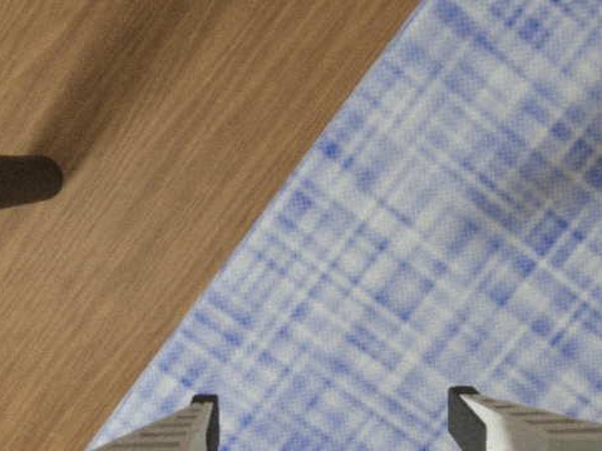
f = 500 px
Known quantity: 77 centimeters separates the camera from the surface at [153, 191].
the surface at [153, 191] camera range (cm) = 77
